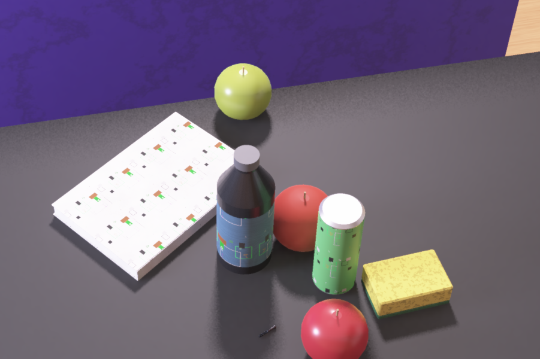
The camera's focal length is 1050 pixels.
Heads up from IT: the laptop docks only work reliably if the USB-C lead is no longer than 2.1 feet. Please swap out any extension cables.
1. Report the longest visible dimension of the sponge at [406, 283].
0.3 feet
